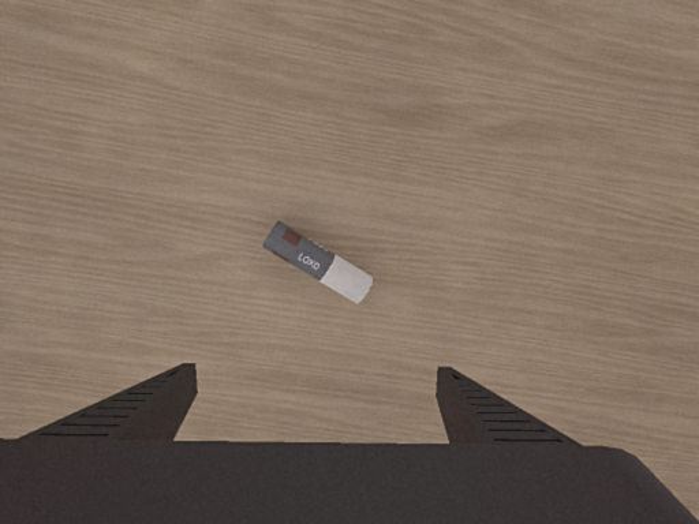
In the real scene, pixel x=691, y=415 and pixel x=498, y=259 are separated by 0.179 m, point to point.
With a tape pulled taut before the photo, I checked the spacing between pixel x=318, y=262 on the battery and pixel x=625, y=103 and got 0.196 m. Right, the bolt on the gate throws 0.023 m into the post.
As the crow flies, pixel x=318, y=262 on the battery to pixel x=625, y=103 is 0.196 m.
